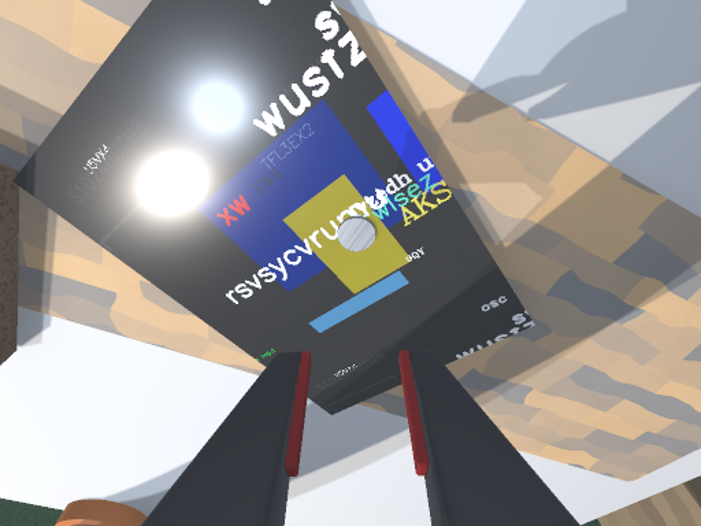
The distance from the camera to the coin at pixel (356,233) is 16.4 centimeters.
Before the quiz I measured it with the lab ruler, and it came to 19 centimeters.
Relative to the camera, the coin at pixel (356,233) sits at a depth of 19 centimeters.
